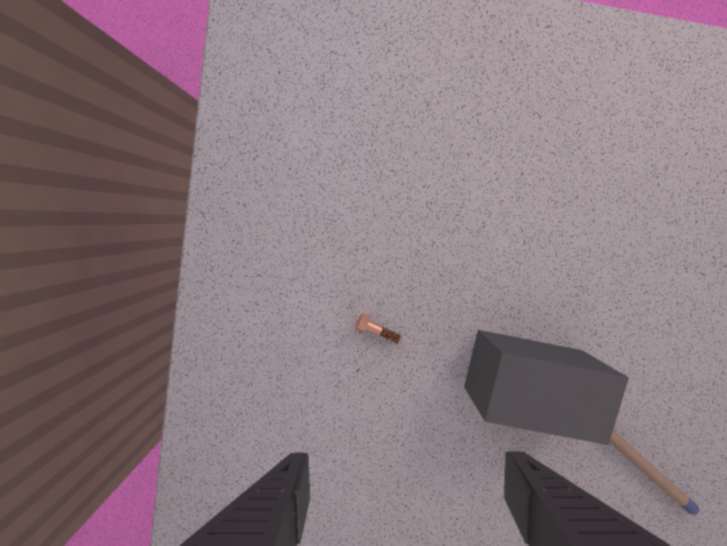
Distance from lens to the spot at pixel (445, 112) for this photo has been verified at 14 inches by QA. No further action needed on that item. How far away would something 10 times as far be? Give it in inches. 140
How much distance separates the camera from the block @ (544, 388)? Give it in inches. 12.6
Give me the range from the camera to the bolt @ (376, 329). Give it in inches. 14.5
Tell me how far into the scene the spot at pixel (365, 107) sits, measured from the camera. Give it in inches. 14
